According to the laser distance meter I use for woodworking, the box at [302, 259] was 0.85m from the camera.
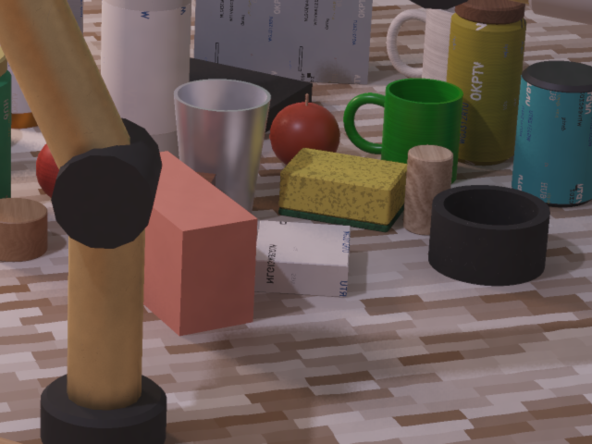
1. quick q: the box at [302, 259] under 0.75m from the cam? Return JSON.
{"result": false}
